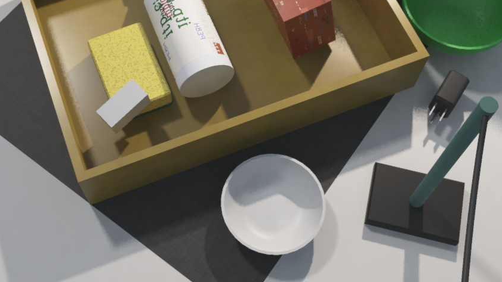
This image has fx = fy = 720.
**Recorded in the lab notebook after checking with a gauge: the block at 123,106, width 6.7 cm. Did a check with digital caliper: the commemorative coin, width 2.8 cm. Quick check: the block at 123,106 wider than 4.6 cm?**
Yes.

